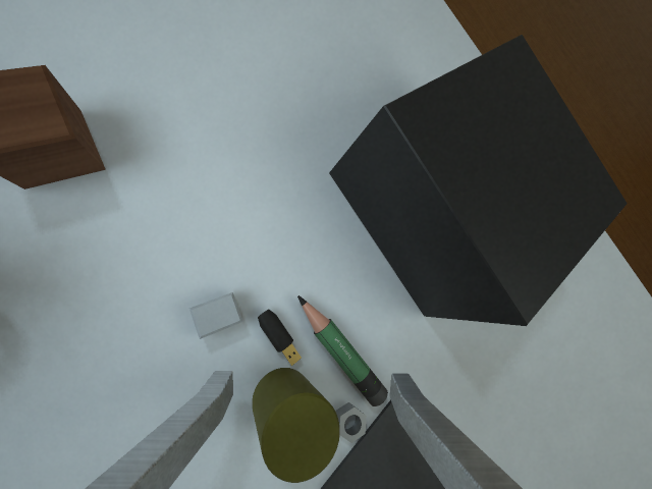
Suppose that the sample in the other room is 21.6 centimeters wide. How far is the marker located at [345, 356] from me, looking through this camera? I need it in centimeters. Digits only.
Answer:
19.6
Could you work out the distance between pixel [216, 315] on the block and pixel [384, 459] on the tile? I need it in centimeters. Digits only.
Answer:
15.7
